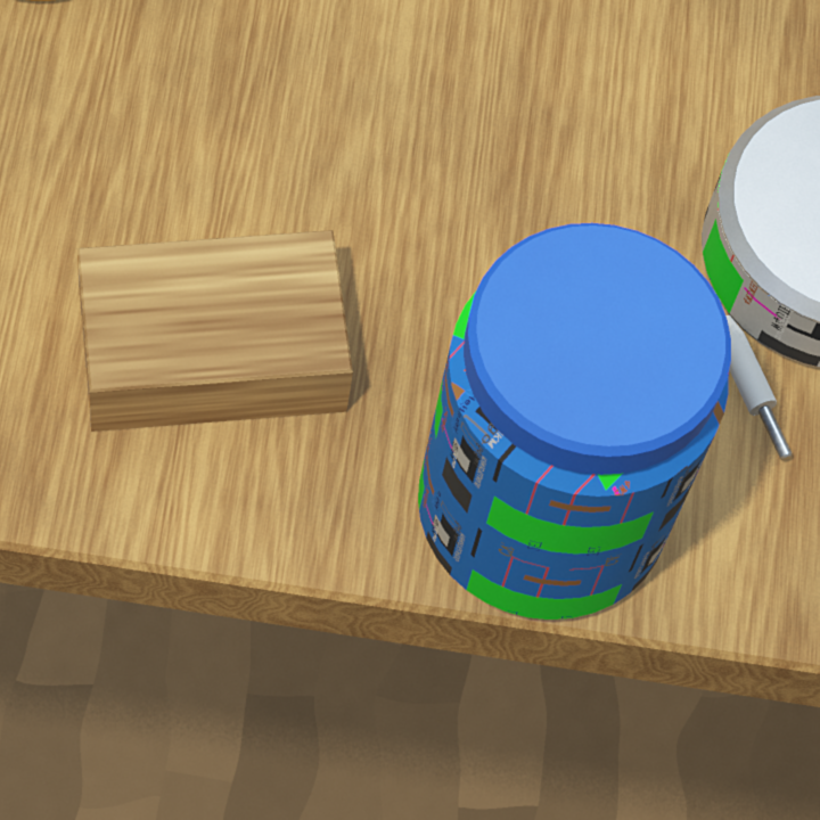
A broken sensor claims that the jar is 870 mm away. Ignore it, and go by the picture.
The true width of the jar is 74 mm.
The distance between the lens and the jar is 657 mm.
